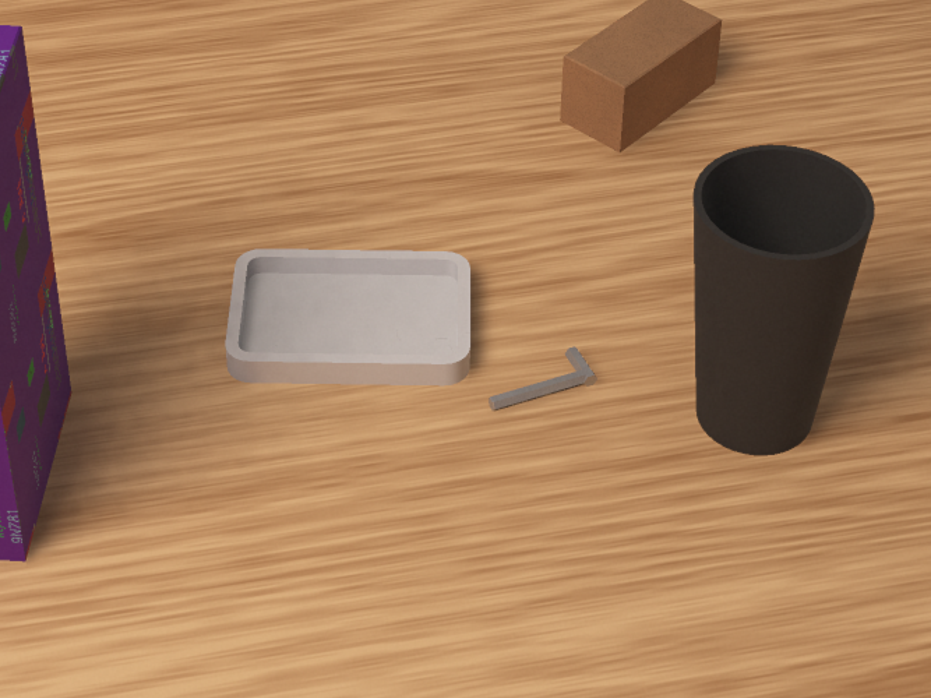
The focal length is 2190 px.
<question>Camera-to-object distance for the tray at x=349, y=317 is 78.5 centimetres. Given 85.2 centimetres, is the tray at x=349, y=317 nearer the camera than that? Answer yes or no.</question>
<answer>Yes.</answer>
